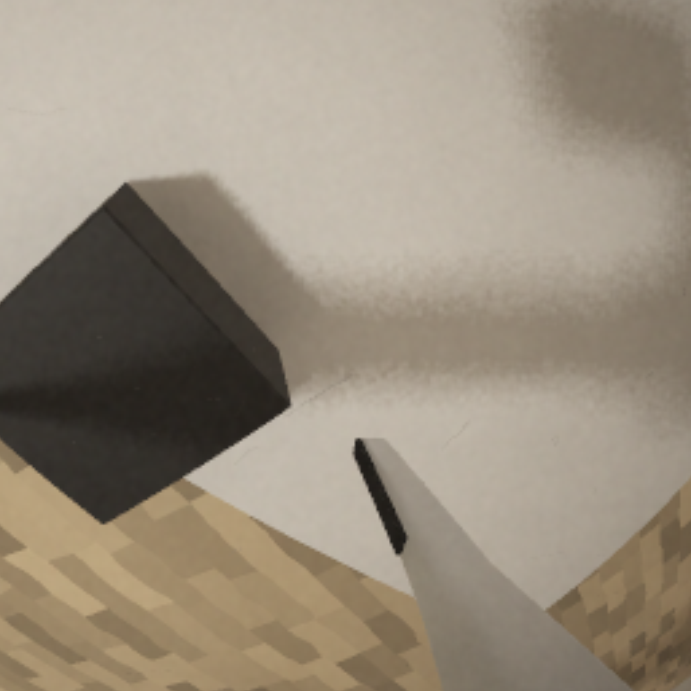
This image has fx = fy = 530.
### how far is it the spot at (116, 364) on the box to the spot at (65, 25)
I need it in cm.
My estimate is 9.1 centimeters.

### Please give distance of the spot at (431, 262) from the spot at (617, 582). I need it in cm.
Straight line: 26.3 centimeters.

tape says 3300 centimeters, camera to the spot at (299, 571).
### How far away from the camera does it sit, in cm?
About 21.3 centimeters, going by the photo. Is 3300 centimeters a typo?

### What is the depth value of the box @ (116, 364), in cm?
It's about 11.7 centimeters away.

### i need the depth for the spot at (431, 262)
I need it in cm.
The spot at (431, 262) sits about 16 centimeters away.

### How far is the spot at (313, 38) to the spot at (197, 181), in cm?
They're about 5 centimeters apart.

